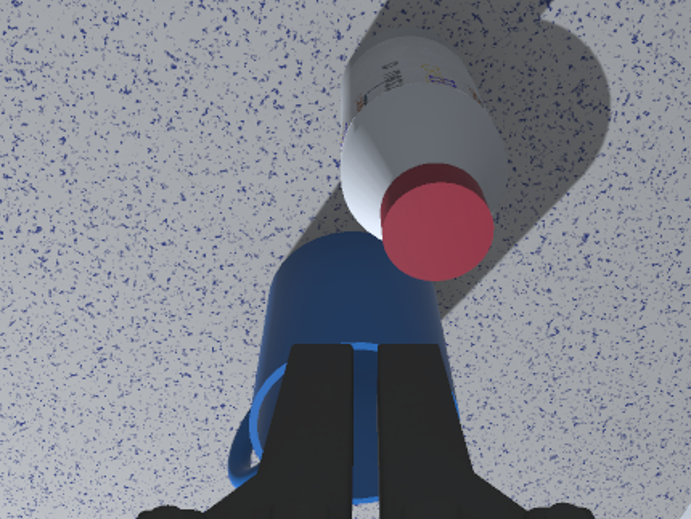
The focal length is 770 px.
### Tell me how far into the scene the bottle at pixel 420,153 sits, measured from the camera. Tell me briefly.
214 millimetres.

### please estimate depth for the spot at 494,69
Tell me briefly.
Maybe 308 millimetres.

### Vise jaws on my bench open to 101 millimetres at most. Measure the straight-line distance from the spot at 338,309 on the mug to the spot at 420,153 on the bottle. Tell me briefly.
Estimated: 95 millimetres.

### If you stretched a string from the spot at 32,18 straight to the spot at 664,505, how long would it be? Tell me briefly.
roughly 401 millimetres

